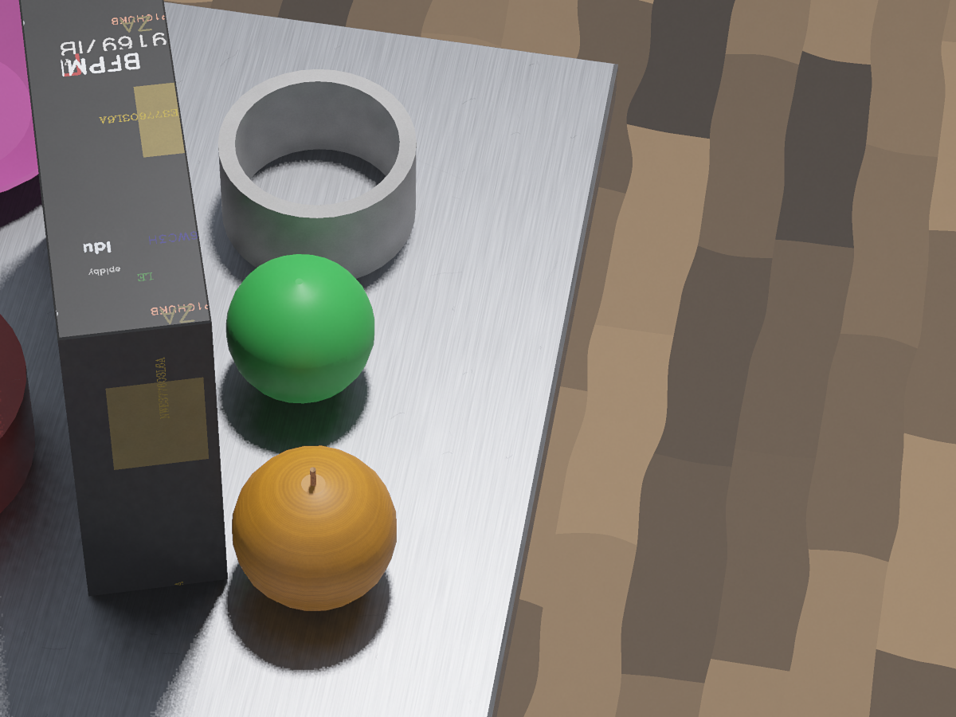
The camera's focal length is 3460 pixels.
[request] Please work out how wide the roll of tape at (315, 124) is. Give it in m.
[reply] 0.09 meters
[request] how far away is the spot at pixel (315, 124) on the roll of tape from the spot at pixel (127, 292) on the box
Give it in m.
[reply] 0.29 meters
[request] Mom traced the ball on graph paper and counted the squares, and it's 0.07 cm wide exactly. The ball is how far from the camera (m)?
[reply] 1.51 meters
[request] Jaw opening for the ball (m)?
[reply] That 0.07 cm doesn't fit this picture. I'd estimate 0.07 meters.
